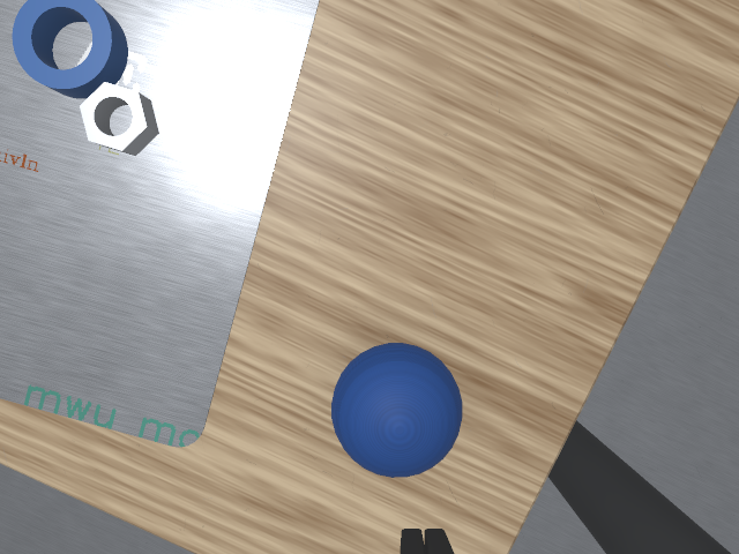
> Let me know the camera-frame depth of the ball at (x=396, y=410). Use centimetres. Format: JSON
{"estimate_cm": 24.9}
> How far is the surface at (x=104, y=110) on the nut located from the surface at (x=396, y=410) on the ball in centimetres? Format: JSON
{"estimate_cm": 22.2}
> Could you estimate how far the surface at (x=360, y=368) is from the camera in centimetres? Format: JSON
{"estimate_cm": 26.5}
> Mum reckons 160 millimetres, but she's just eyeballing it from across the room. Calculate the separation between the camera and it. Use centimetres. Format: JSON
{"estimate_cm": 26.5}
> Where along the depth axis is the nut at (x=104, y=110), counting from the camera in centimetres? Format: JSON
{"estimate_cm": 29.7}
